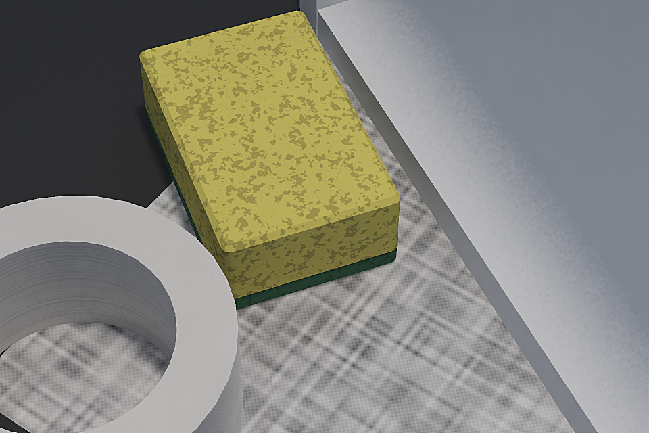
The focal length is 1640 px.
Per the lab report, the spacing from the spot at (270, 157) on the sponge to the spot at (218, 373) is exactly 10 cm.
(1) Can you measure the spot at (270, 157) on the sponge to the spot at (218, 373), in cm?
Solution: 10
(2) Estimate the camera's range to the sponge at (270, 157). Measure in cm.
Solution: 59.2
